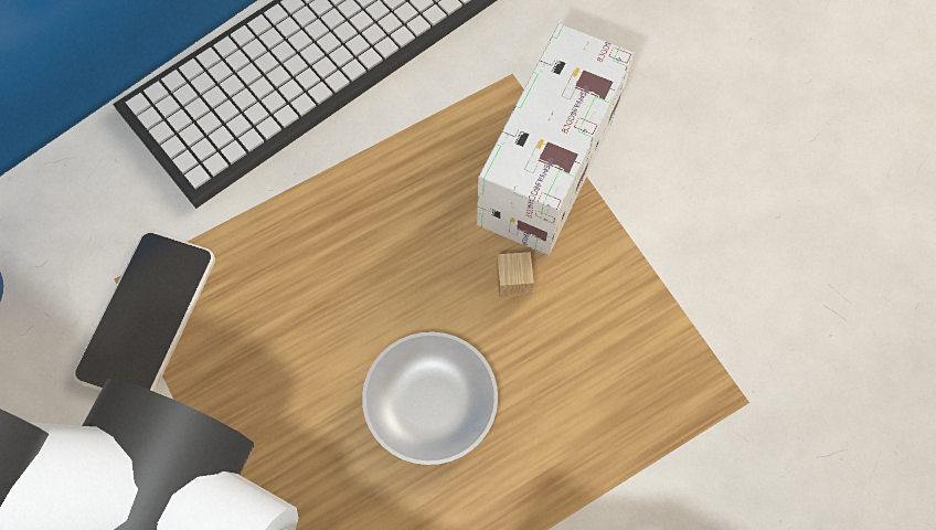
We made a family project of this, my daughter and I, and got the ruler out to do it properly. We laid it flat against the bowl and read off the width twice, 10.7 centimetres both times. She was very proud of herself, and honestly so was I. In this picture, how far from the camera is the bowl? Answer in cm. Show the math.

Physical size = 10.7 cm (from the question)
Edges: (362, 398), (497, 398)
Size in pixels = 497 - 362 = 135 px
Focal length ~ 980 px
Distance from the camera = focal length * physical size / size in pixels = 980 * 10.7 / 135 = 77.7 cm
